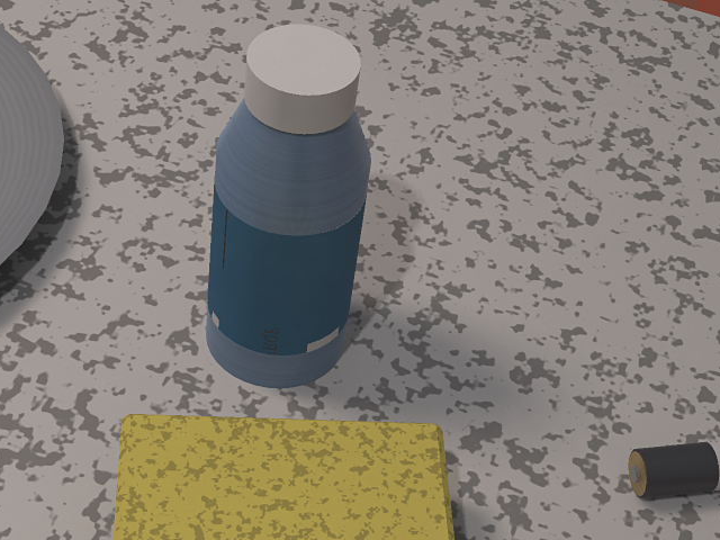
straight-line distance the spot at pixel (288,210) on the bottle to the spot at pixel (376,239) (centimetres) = 10
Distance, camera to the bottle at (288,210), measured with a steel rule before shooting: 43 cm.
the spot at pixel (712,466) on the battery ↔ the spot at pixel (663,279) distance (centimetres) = 9
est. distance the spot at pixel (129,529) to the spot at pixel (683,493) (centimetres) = 16
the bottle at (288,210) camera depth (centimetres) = 43
